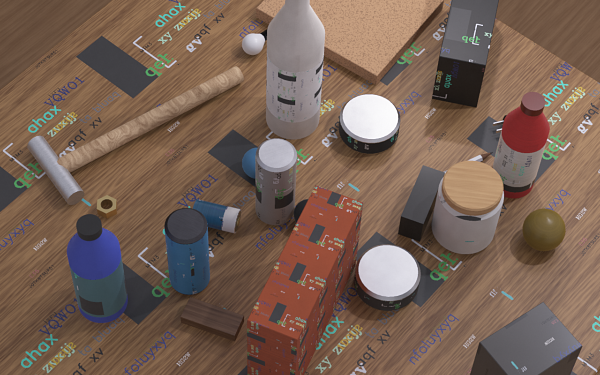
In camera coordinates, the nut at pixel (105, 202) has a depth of 187 cm.
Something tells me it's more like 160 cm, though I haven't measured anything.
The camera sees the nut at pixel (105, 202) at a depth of 187 cm.
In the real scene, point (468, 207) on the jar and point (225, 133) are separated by 38 cm, point to point.
